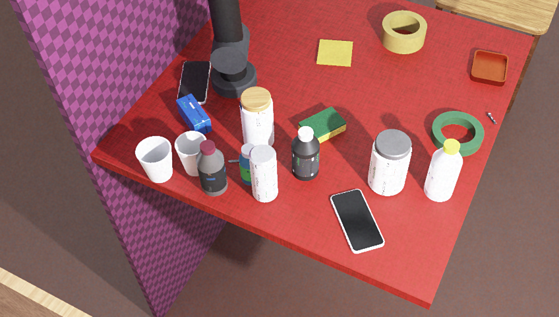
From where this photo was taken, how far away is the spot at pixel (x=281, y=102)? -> 144 centimetres
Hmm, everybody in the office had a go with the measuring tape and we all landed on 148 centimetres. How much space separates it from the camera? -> 148 centimetres
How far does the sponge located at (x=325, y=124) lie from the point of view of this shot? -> 139 centimetres
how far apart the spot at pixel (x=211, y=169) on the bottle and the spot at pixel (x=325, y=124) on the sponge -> 30 centimetres
